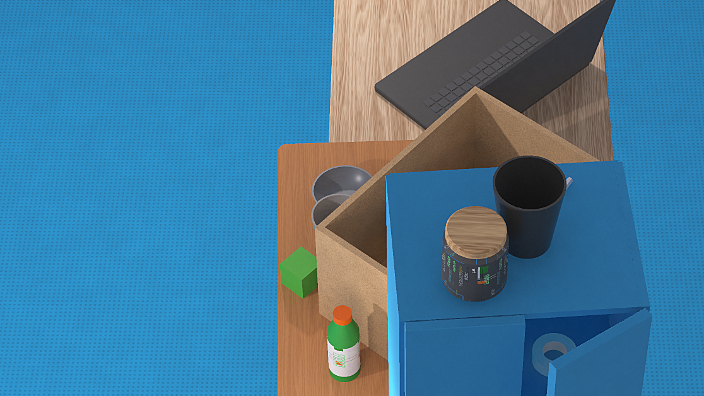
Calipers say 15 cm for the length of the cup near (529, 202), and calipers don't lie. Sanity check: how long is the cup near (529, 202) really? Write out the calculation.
Actual size = 15.0 cm (given)
Answer: 15.0 cm
